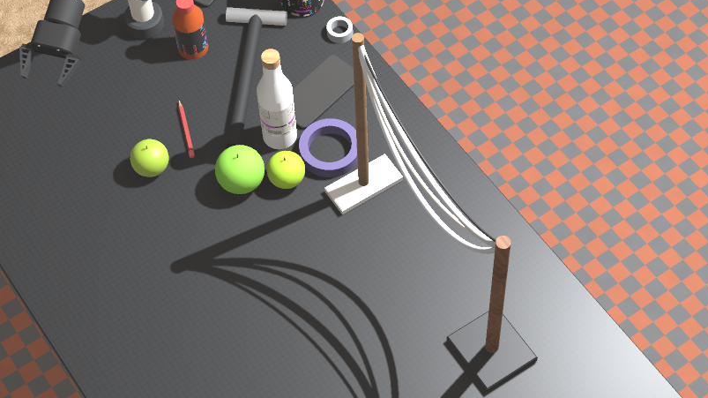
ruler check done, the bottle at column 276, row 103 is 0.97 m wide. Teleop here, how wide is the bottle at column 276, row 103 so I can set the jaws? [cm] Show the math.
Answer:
0.97 m can't be right, so I'll go by the picture.
Distance ≈ 253.4 cm
Edge pixels: (258, 100), (292, 97)
Apparent span = √((292 - 258)² + (100 - 97)²) = 34 px
Focal length ≈ 1510 px
Real span = distance · apparent span / focal length = 253.4 · 34 / 1510 = 5.7 cm
